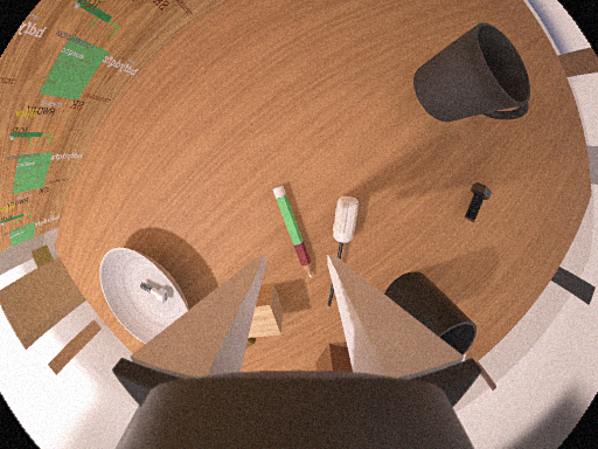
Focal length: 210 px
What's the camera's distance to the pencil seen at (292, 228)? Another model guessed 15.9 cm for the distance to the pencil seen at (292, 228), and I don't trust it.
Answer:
Roughly 20.6 cm
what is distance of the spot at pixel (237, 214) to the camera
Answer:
Roughly 21.3 cm
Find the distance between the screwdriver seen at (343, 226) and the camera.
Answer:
Roughly 19.4 cm
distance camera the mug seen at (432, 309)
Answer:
Roughly 15.9 cm
